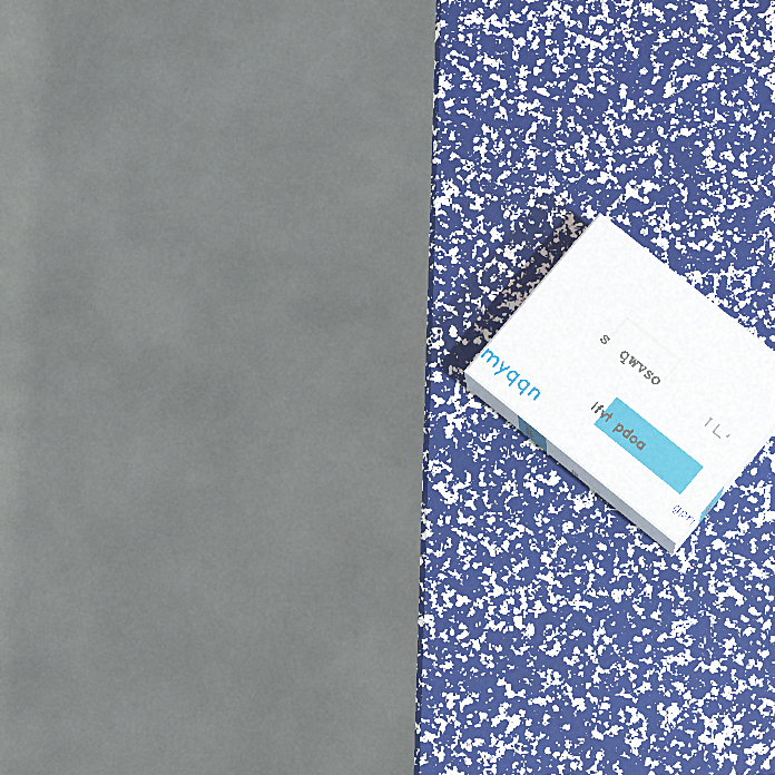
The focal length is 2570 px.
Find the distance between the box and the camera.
82.5 centimetres
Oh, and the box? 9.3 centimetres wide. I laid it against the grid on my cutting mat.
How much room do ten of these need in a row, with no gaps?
93 centimetres
